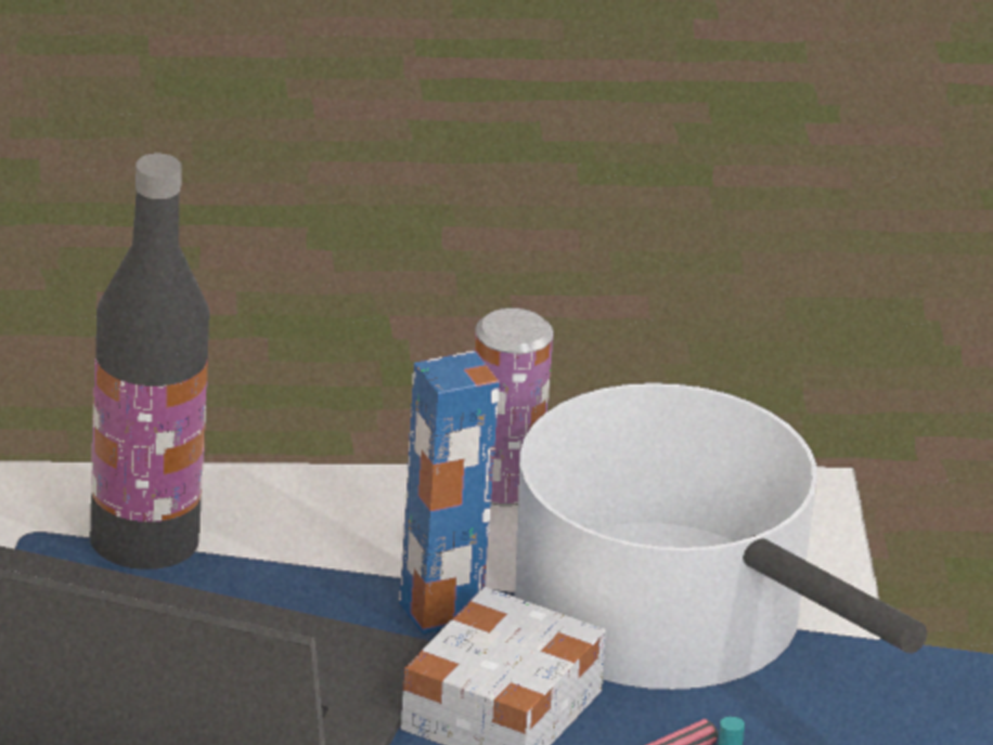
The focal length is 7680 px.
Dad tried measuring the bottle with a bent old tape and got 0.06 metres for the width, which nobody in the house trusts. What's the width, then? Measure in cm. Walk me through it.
Distance ≈ 517.3 cm
Endpoints: (95, 359), (206, 364)
Size in the image = √((206 - 95)² + (364 - 359)²) = 111 px
Real size = distance · size in the image / focal length = 517.3 · 111 / 7680 = 7.5 cm
